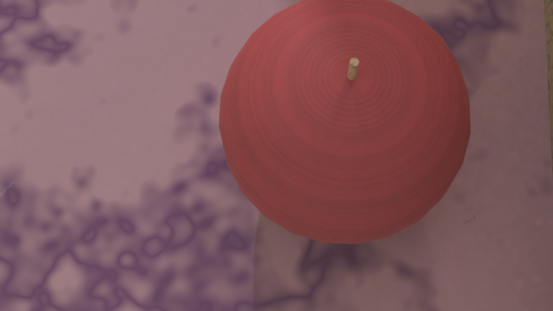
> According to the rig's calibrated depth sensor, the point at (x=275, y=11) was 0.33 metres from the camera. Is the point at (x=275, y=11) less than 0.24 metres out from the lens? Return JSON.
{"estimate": false}
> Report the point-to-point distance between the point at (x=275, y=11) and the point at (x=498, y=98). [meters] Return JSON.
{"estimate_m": 0.089}
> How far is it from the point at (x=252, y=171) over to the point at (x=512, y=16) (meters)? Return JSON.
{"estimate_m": 0.133}
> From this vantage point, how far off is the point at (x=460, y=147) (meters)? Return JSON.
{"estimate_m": 0.259}
